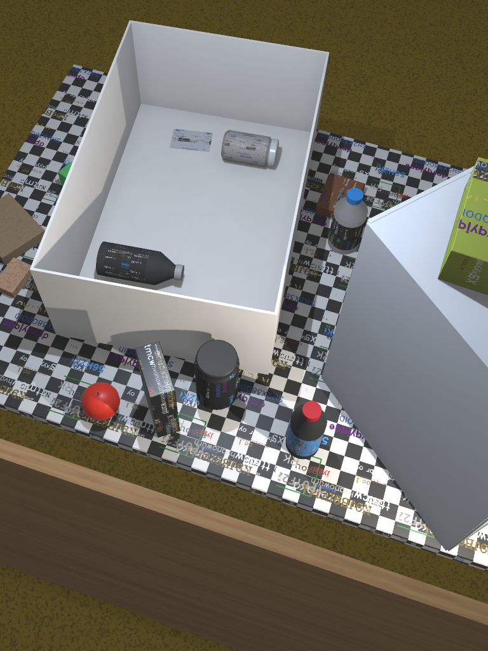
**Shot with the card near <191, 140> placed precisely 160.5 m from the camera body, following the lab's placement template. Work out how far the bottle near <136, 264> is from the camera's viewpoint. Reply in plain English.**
That's 137.7 centimeters.

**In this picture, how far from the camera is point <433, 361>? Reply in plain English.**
Close to 95 centimeters.

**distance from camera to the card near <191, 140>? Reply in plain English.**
About 160.5 centimeters, going by the photo. Is 160.5 m a typo?

